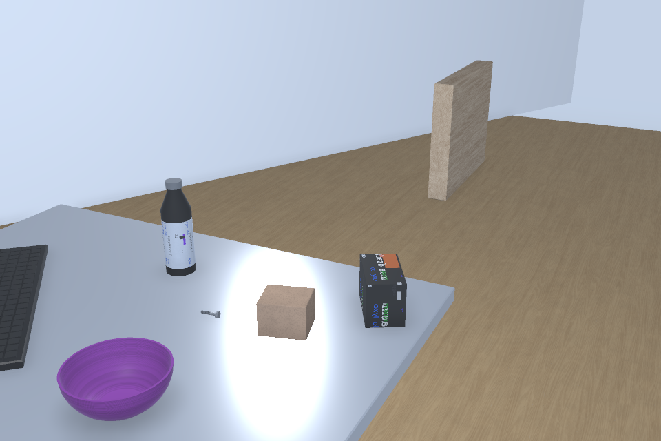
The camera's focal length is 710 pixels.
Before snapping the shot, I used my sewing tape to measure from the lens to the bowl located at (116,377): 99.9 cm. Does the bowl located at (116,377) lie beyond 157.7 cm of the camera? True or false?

False.

